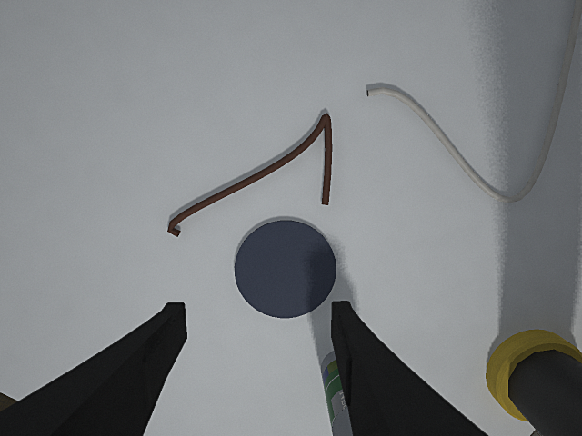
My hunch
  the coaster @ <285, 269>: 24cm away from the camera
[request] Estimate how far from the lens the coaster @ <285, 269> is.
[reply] ~32cm
